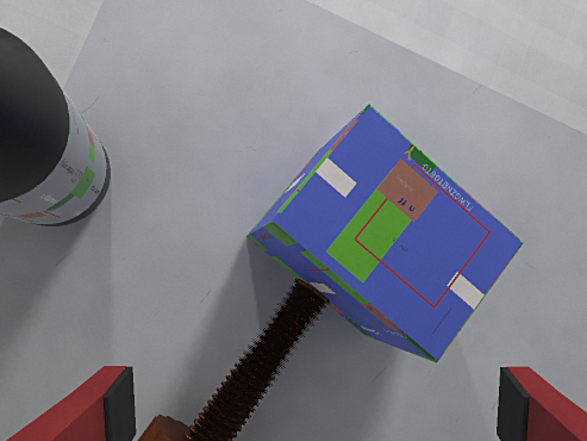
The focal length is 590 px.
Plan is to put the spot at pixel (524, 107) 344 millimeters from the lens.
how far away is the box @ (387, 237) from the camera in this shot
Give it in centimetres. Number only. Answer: 20.4
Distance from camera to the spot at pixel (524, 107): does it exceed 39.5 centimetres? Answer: Nope
